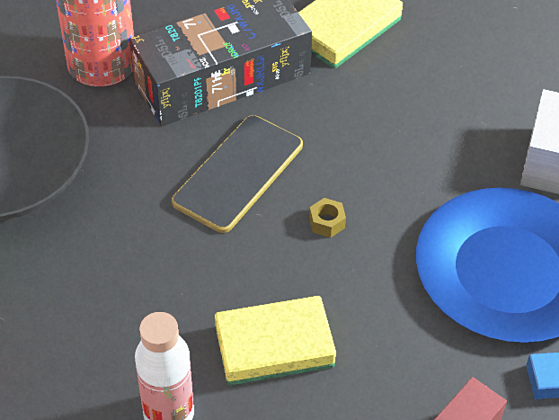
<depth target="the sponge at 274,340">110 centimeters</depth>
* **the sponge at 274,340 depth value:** 110 centimeters
